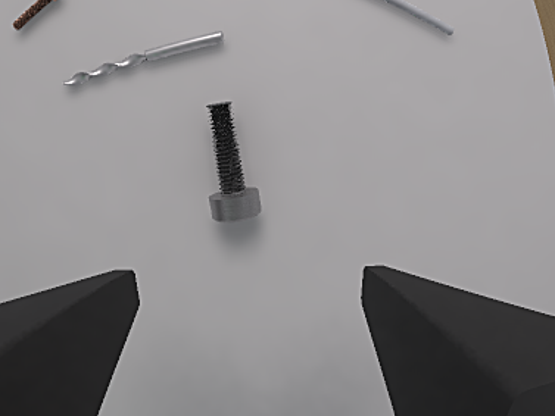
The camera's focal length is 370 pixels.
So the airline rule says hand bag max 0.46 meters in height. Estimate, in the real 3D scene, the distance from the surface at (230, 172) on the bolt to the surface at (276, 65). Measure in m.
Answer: Approximately 0.055 meters.
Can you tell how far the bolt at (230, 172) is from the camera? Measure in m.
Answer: Approximately 0.157 meters.
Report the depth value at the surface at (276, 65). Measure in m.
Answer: Approximately 0.161 meters.
